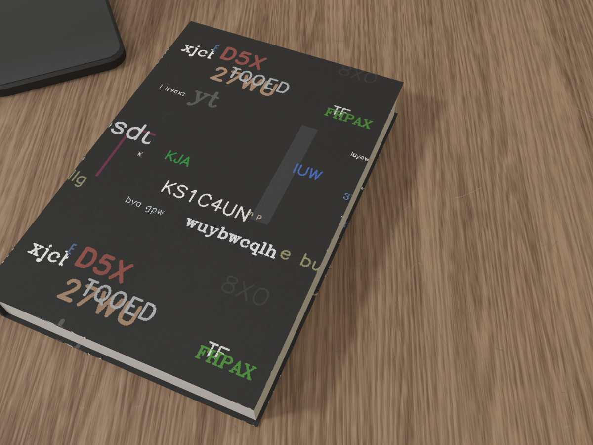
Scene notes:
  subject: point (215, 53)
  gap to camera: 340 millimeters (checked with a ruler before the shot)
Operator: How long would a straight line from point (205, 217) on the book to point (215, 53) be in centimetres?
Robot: approx. 10.8 cm
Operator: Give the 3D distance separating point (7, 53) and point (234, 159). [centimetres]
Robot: approx. 17 cm
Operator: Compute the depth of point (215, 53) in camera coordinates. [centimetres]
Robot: 34 cm
